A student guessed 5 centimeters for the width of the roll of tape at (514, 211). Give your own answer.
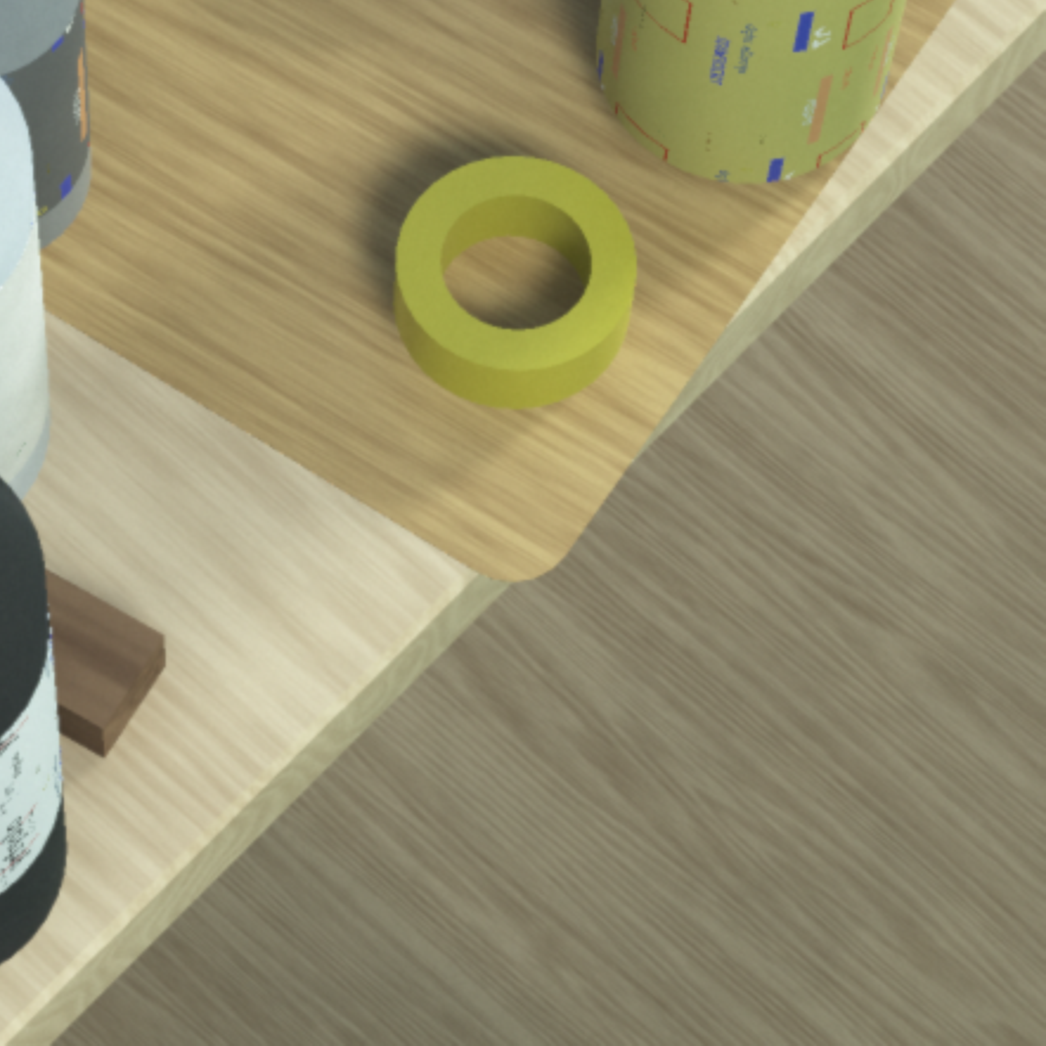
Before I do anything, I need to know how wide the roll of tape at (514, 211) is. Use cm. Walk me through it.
Distance ≈ 108.2 cm
Endpoints: (396, 282), (633, 282)
Size in the image = 633 - 396 = 237 px
Focal length ≈ 5130 px
Real size = distance × size in the image / focal length = 108.2 × 237 / 5130 = 5.0 cm
